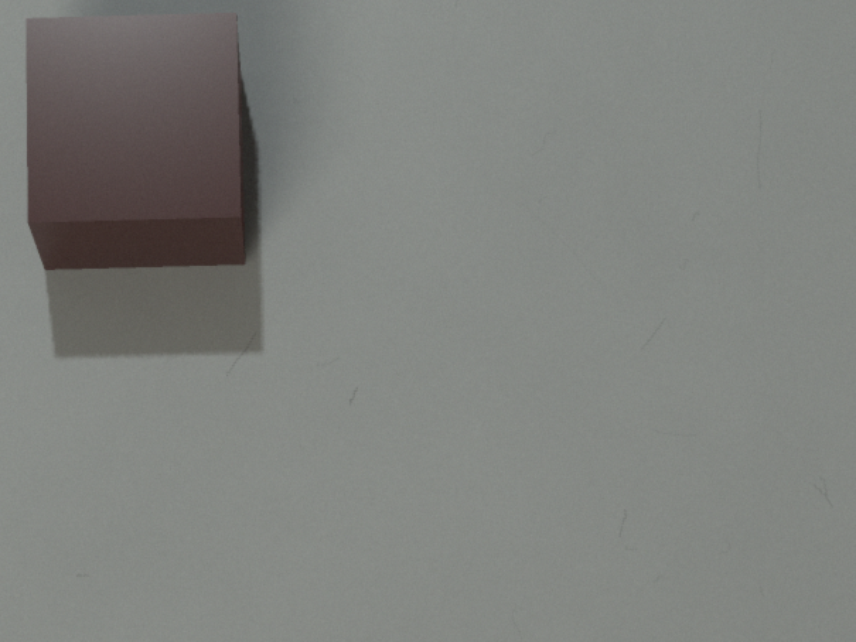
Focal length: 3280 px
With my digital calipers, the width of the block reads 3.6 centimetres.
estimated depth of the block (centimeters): 55.3
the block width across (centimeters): 3.6
